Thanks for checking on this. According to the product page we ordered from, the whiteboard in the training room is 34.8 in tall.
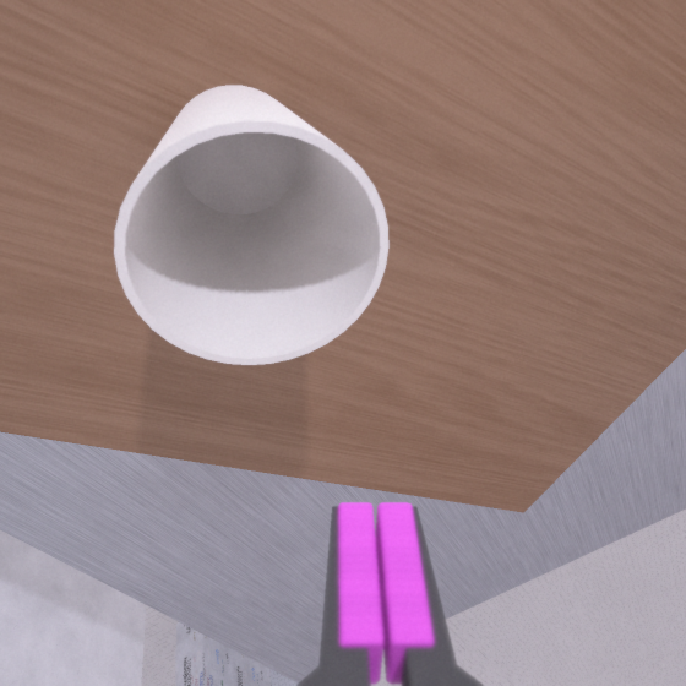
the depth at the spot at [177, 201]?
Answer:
about 9.1 in
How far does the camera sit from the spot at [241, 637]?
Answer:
about 20.7 in
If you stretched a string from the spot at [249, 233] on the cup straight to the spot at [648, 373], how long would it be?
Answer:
about 12.8 in
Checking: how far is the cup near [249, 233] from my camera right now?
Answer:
about 9.9 in
